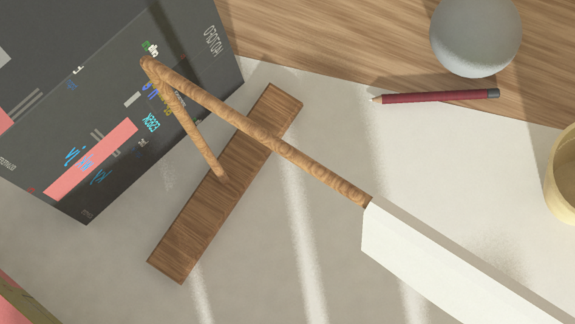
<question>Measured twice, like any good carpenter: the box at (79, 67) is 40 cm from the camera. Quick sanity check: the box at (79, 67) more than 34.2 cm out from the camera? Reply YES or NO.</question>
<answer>YES</answer>
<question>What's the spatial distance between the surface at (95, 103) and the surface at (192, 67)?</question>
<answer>6.8 cm</answer>
